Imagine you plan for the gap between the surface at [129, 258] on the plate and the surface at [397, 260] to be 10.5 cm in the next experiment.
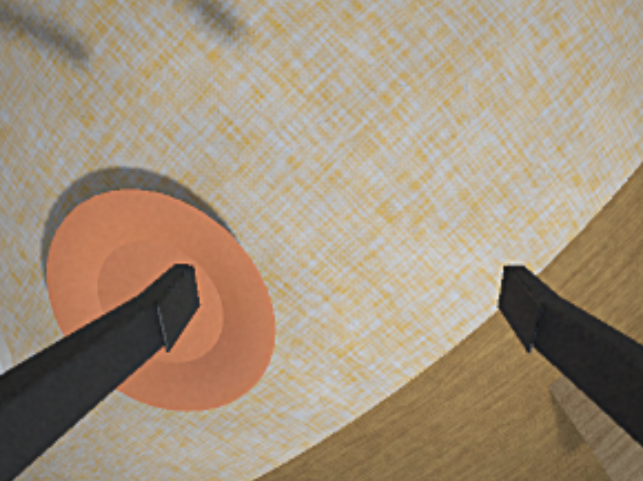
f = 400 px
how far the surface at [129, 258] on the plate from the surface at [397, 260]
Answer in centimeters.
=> 18.1 cm.
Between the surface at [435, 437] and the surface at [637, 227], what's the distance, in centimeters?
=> 116.9 cm.
